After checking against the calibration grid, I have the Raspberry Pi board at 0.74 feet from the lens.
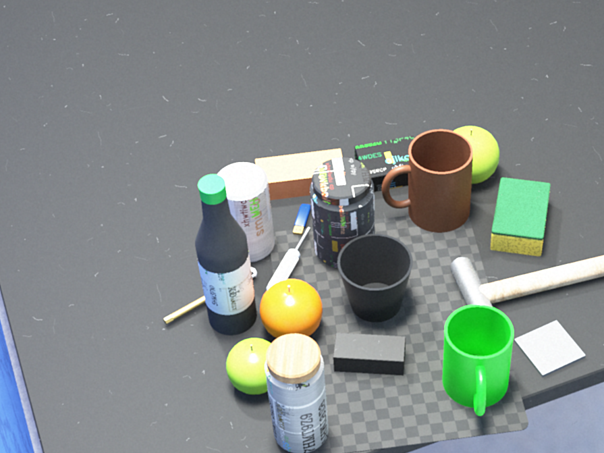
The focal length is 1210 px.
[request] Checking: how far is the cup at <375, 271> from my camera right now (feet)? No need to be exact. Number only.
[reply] 5
